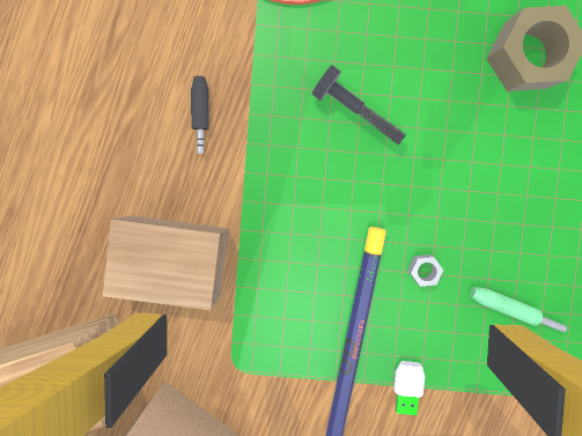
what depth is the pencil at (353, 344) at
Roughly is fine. around 23 cm
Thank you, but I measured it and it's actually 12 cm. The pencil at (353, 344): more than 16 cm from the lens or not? no
